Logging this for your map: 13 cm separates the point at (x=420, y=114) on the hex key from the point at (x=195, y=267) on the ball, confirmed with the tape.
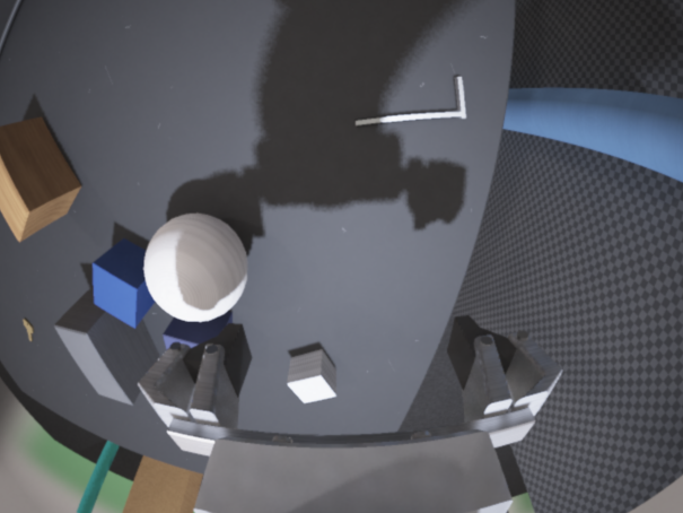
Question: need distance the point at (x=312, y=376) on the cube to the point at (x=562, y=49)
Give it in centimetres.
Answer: 70.3 cm

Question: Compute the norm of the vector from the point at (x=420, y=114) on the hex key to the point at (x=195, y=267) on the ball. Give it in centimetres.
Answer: 13 cm

